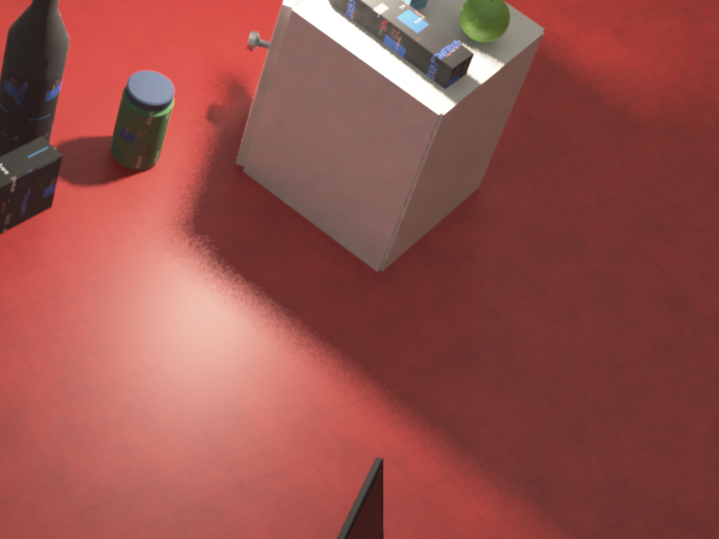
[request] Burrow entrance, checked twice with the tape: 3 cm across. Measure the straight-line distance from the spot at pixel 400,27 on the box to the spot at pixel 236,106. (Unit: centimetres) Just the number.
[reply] 39
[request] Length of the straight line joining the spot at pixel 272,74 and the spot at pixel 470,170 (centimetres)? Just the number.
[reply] 31
